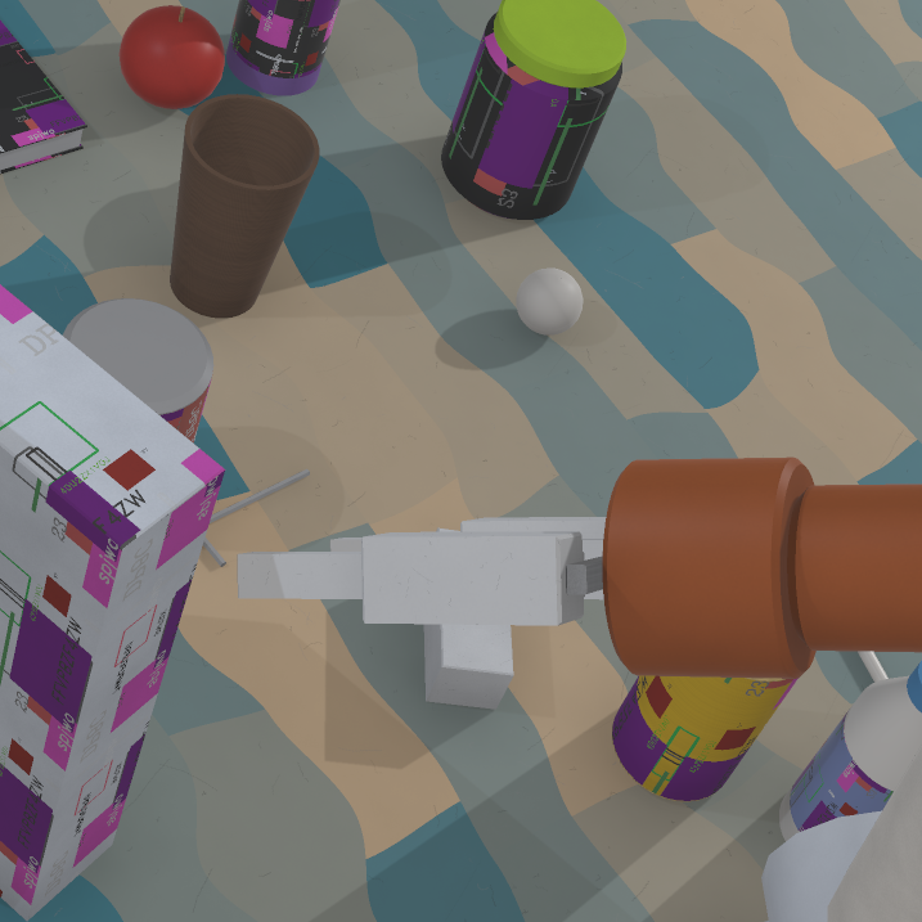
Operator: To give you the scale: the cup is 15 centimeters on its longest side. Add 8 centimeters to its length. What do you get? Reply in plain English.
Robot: That comes to 23 centimeters.
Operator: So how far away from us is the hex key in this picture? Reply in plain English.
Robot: 133.4 centimeters.
